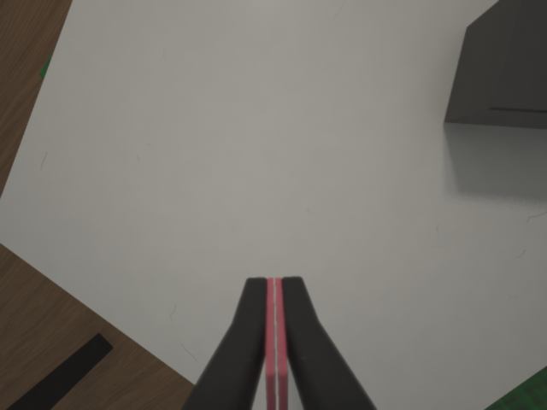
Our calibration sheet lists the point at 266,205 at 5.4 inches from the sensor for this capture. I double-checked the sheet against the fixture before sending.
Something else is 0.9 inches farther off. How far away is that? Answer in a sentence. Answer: That comes to 6.3 inches.
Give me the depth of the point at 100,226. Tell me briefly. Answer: Depth: 6.2 inches.
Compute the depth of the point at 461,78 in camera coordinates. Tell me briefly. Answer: 4.1 inches from the camera.
